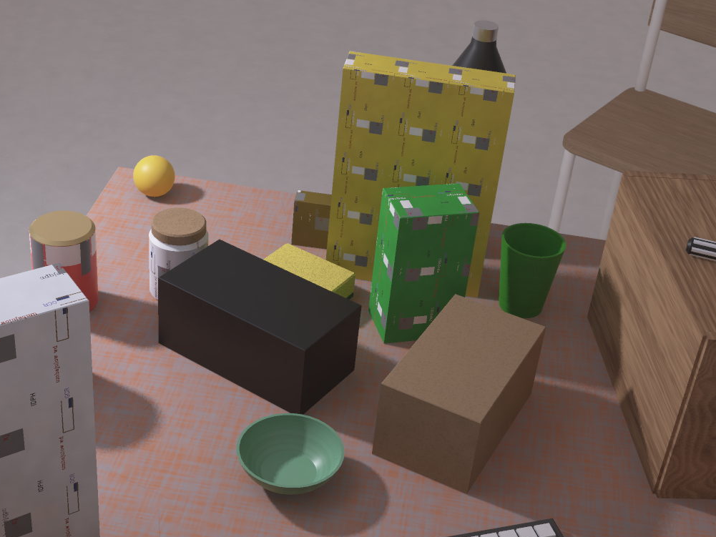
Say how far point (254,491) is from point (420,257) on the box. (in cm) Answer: 33 centimetres
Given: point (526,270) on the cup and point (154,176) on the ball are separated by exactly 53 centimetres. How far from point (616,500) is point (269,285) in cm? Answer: 44 centimetres
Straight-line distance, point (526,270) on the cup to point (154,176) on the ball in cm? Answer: 53 centimetres
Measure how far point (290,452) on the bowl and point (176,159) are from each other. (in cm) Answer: 232 centimetres
